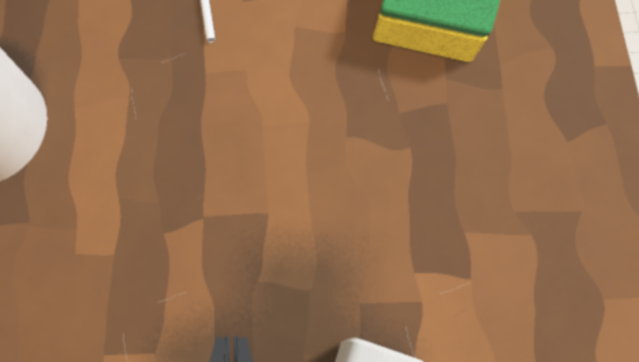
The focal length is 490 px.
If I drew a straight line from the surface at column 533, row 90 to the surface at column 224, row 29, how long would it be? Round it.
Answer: about 20 cm
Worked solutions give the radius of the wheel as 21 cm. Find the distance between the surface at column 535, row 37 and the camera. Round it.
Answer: about 35 cm
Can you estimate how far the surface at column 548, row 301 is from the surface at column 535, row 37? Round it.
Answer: about 17 cm
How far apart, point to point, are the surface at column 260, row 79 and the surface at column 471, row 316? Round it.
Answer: about 19 cm
